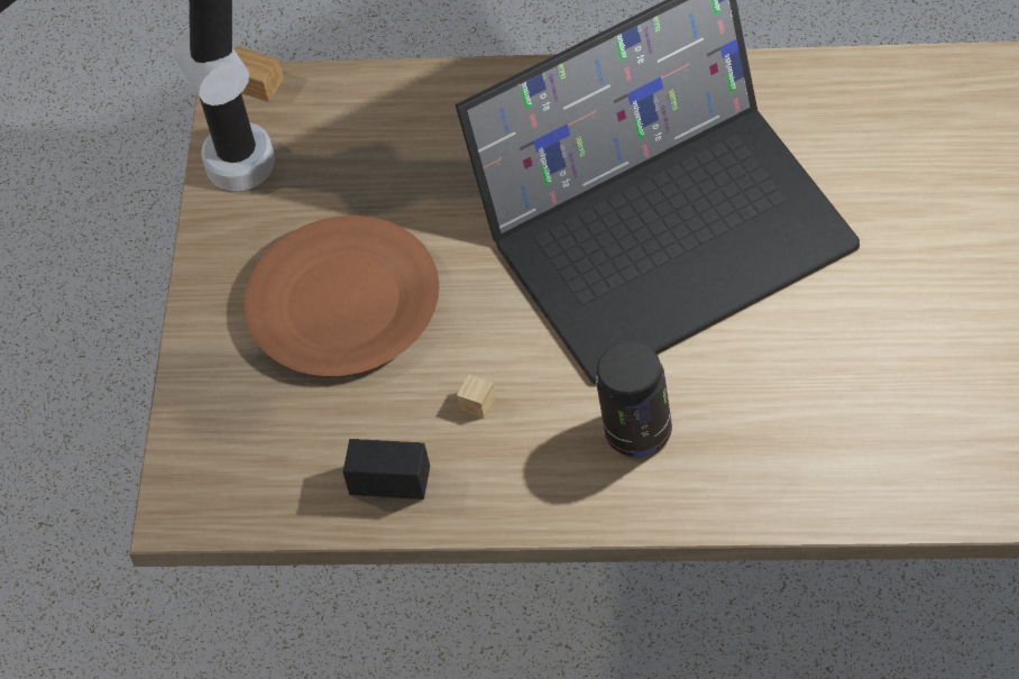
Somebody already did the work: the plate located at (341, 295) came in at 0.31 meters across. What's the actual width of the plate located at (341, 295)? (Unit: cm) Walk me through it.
Real size ≈ 31.0 cm (as stated)
There's nothing to calculate: the width is 31.0 cm.
